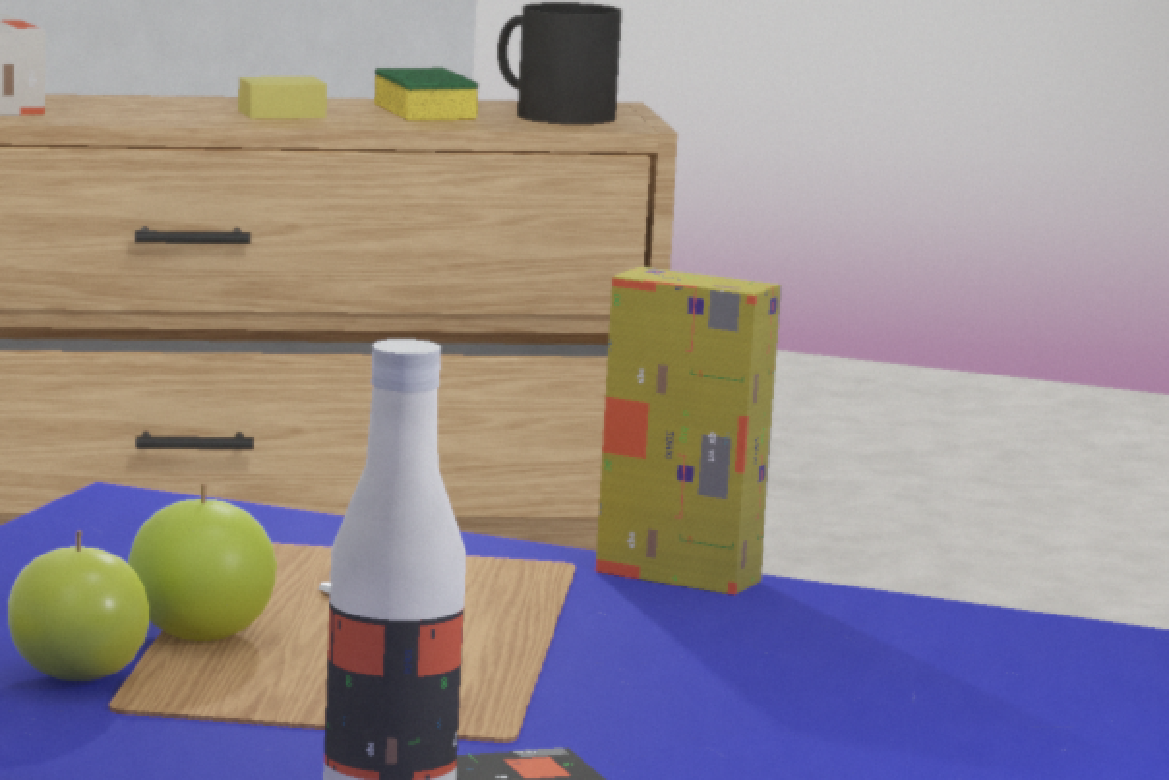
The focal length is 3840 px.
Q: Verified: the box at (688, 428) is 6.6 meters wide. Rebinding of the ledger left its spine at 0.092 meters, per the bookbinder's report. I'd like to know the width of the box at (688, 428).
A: Roughly 0.09 meters. The 6.6 meters figure must have the wrong number or unit.
